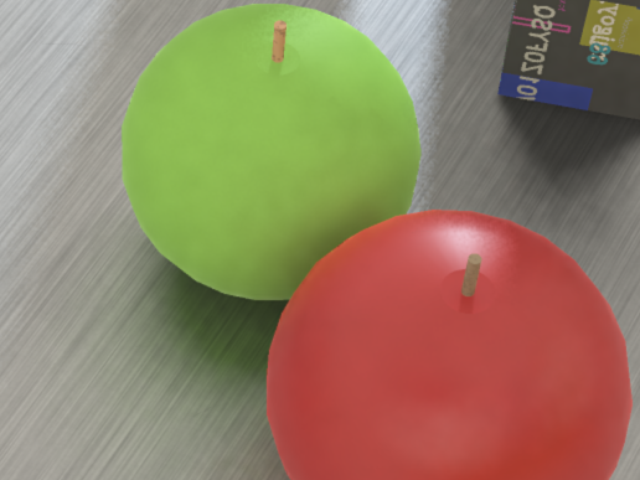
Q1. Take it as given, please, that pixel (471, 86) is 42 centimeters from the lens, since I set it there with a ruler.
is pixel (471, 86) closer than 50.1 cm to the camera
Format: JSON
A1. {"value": true}

